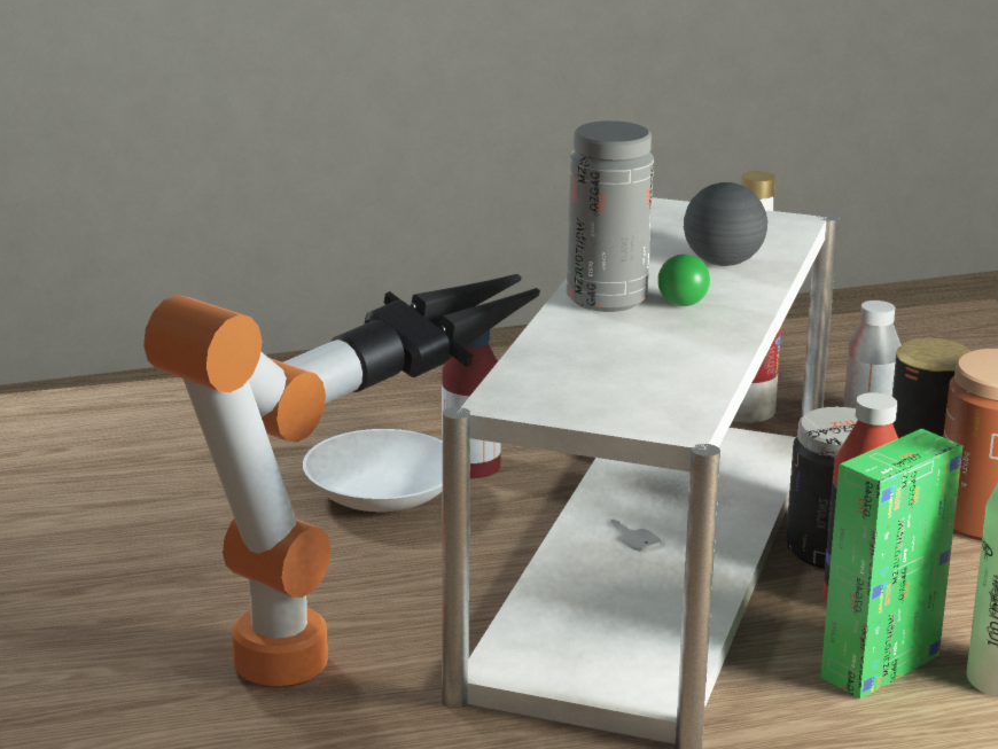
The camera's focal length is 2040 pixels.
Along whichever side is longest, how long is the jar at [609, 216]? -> 0.14 m.
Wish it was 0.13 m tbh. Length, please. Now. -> 0.14 m.
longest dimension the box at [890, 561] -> 0.18 m.
